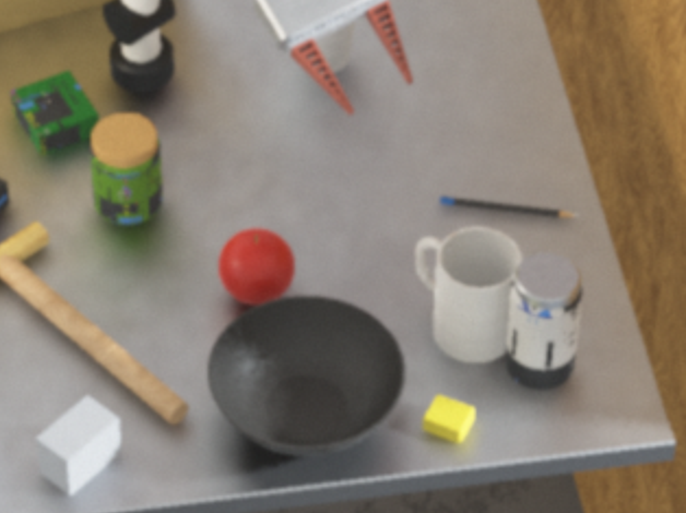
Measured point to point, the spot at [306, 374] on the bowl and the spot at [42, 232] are 1 foot apart.
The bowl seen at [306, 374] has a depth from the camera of 9.4 feet.
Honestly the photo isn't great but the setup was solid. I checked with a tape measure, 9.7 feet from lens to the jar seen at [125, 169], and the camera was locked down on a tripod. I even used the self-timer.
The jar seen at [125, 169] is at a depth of 9.7 feet.
